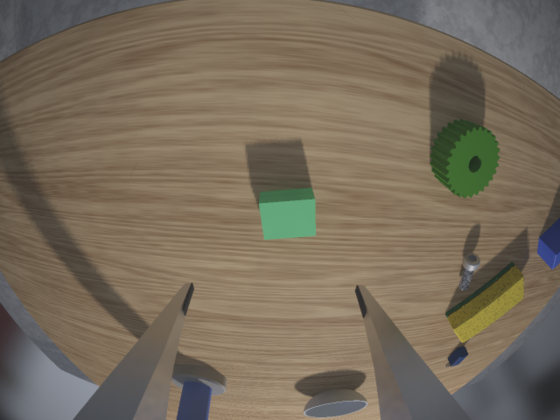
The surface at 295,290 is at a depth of 22.2 cm.
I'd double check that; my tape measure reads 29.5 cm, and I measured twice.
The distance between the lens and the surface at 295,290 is 29.5 cm.
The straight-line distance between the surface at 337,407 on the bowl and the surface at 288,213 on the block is 60.4 cm.
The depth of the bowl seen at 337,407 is 51.1 cm.
